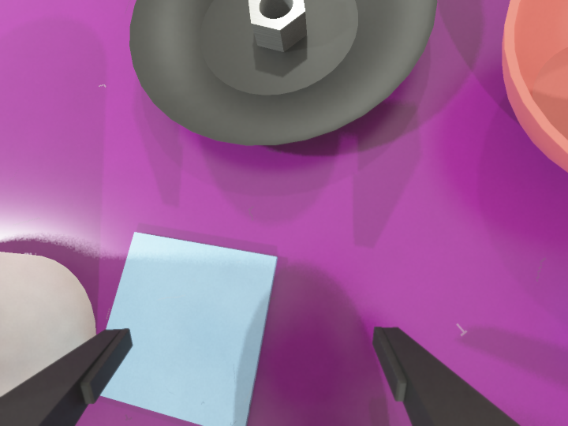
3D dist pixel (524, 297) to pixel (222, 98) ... 15.1 cm
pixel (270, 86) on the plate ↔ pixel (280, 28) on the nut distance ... 2.5 cm
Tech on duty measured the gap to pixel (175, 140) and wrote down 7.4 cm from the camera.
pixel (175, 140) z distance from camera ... 7.4 cm
